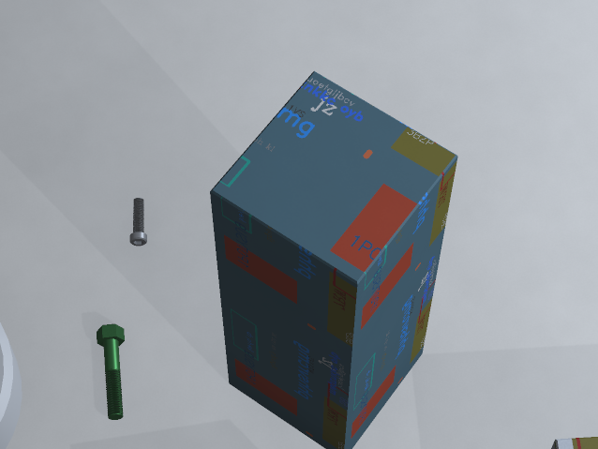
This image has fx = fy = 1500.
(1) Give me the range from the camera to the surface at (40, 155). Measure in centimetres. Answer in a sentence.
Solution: The surface at (40, 155) sits about 83.9 centimetres away.
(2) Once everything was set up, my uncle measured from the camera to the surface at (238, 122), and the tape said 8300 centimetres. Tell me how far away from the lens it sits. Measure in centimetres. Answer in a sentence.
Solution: I think there's been a mix-up: it looks like 84.9 centimetres, not 8300 centimetres.
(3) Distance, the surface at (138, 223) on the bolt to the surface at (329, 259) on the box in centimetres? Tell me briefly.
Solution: About 24.6 centimetres, straight-line.
